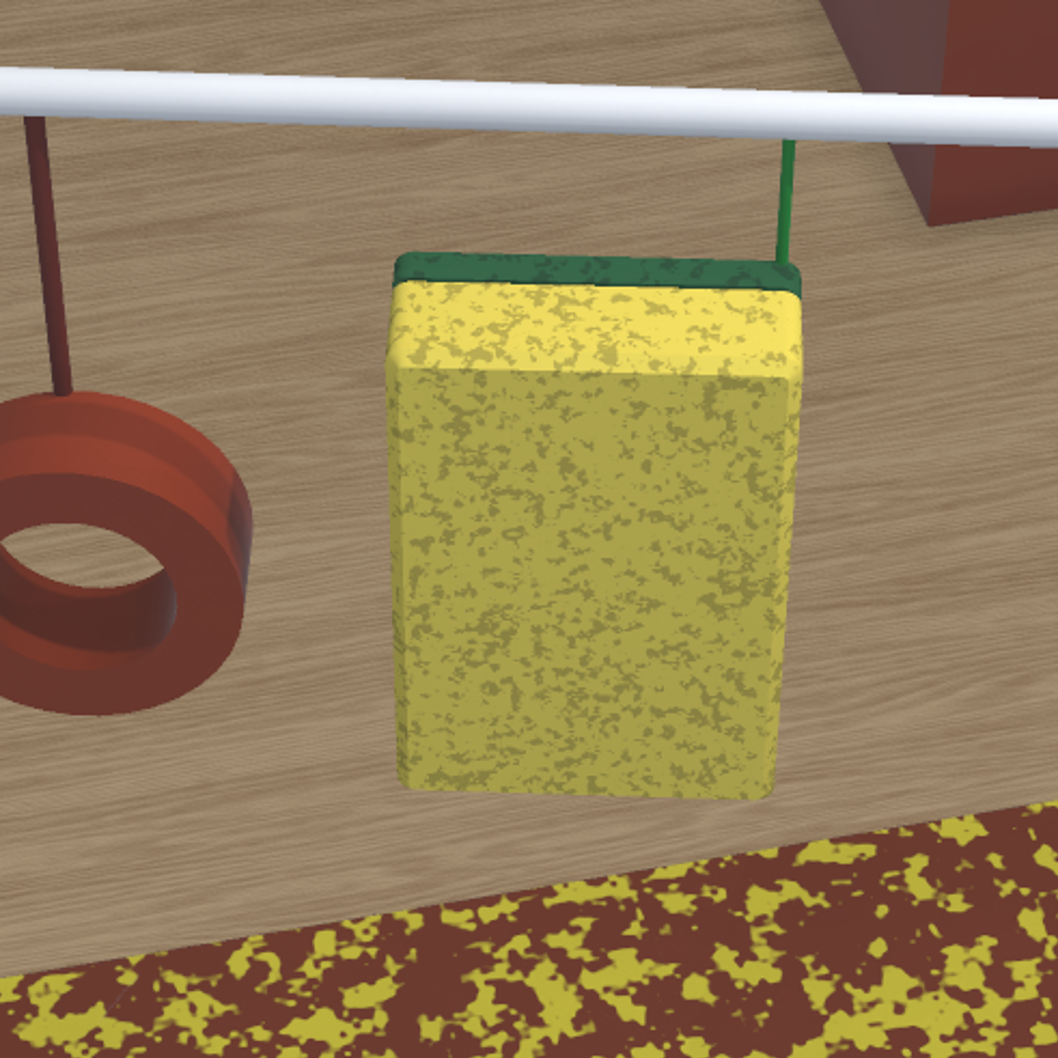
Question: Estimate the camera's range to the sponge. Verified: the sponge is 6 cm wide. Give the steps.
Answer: Actual size ≈ 6.0 cm, as given
Opposite edges: (390, 520), (791, 530)
Size in the image = √((791 − 390)² + (530 − 520)²) = 401 px
Focal length ≈ 3940 px
Distance = focal length × actual size / size in the image = 3940 × 6.0 / 401 = 59.0 cm
